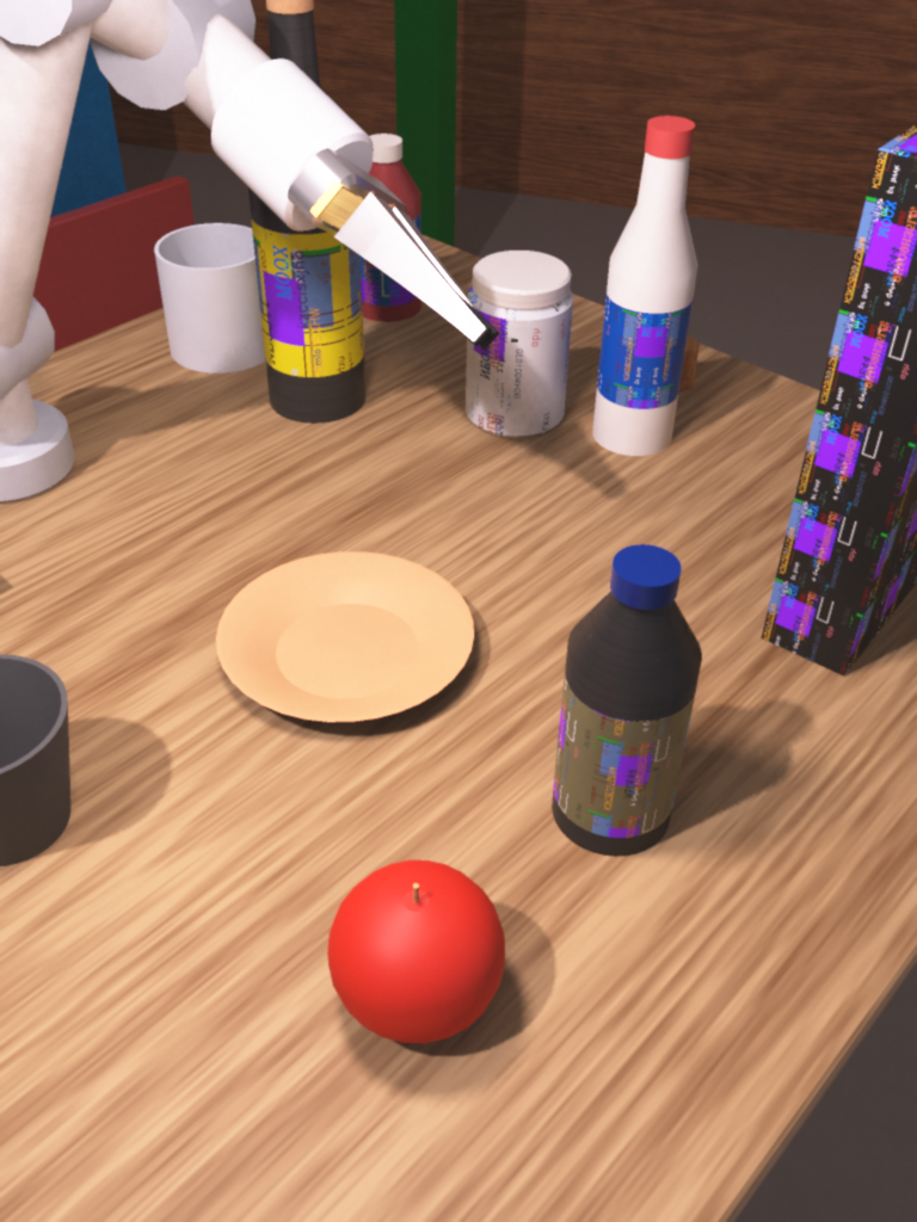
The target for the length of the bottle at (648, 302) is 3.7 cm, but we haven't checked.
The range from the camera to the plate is 72.7 cm.
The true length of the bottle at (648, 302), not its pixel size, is 23.4 cm.
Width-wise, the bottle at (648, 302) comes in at 5.8 cm.
